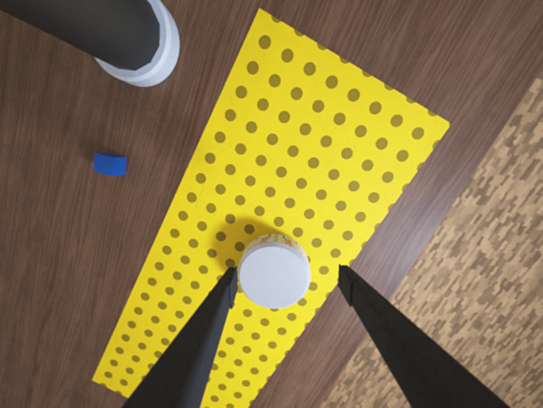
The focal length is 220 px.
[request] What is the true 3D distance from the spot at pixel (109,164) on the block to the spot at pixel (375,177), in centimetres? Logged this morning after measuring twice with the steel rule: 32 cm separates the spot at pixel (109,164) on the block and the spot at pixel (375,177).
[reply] 32cm
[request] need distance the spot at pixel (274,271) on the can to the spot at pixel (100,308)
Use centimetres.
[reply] 28.8cm
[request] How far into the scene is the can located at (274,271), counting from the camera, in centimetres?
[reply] 26cm
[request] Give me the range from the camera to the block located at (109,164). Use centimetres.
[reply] 26.1cm
